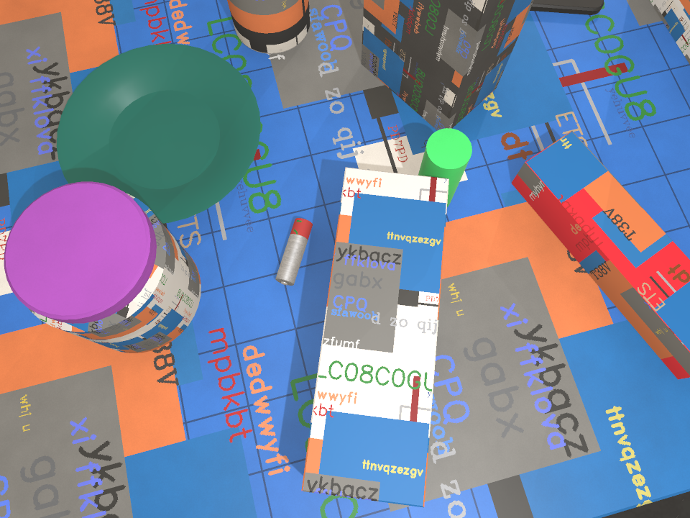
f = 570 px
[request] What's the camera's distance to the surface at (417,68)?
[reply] 16.8 in
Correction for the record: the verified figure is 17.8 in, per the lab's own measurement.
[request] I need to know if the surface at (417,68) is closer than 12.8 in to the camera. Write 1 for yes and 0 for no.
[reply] 0
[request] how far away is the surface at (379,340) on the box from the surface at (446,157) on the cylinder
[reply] 5.4 in
